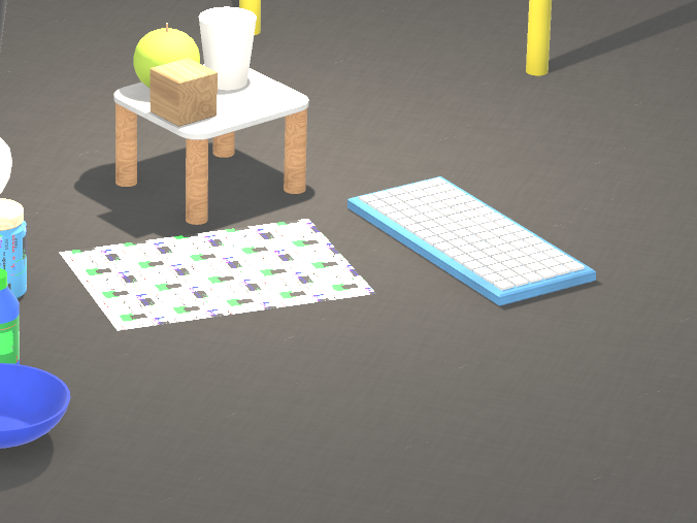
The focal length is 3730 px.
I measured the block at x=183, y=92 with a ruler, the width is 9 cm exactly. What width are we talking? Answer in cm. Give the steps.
Physical size: about 9.0 cm (as stated)
There's nothing to calculate: the width is 9.0 cm.
